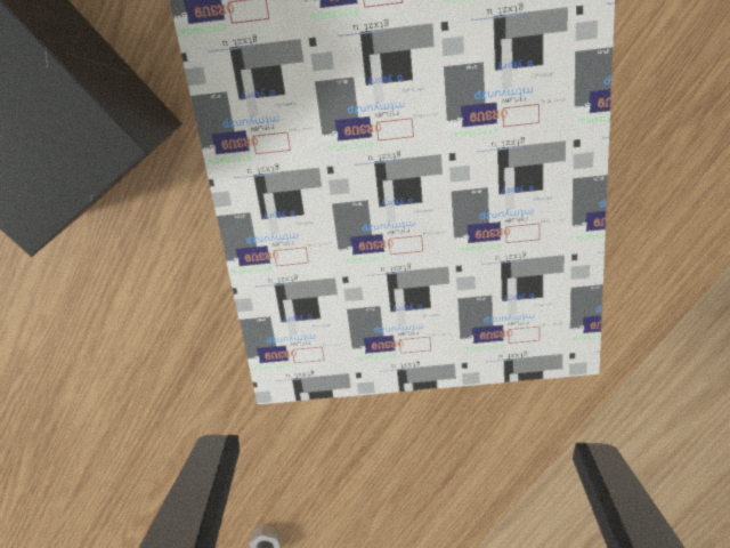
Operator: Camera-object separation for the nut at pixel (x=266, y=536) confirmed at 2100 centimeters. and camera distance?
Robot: That 2100 centimeters doesn't fit this picture. I'd estimate 44 centimeters.
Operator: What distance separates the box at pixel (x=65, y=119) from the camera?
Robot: 28 centimeters
